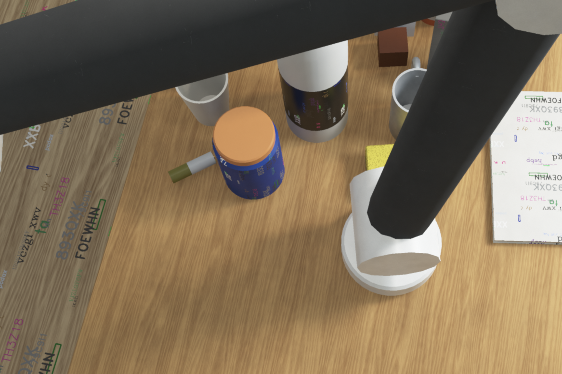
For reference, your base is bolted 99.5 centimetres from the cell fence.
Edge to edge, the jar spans 8.1 centimetres.
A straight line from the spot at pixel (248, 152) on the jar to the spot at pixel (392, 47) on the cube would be 28.7 centimetres long.
